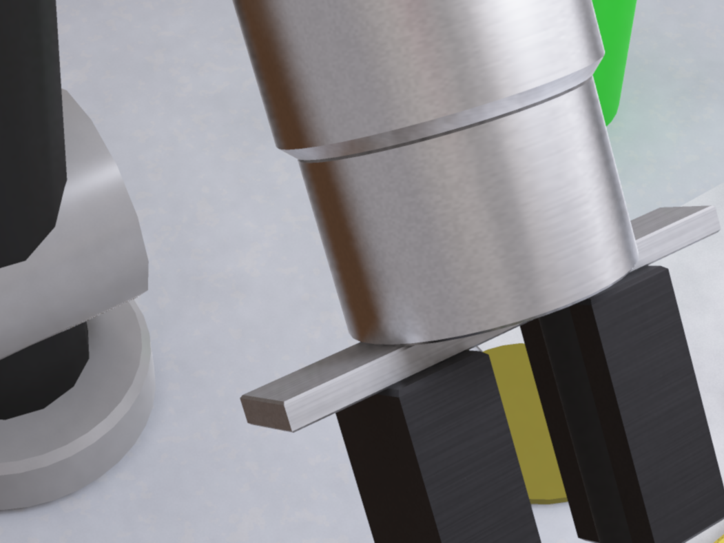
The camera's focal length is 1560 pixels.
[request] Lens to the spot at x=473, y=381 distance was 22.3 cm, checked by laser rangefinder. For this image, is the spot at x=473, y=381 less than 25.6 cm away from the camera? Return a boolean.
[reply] true
